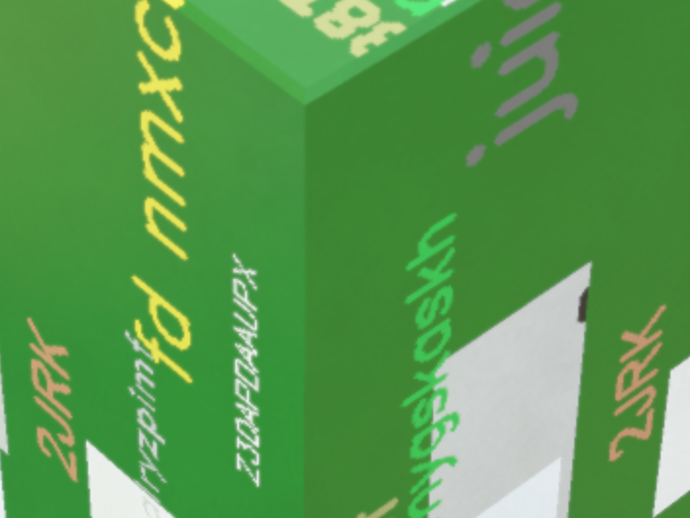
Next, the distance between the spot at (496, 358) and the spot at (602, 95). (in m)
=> Approximately 0.028 m.
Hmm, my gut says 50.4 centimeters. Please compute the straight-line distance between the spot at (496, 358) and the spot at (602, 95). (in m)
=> About 0.028 m.
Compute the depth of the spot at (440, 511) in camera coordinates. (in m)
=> The camera is 0.289 m from the spot at (440, 511).
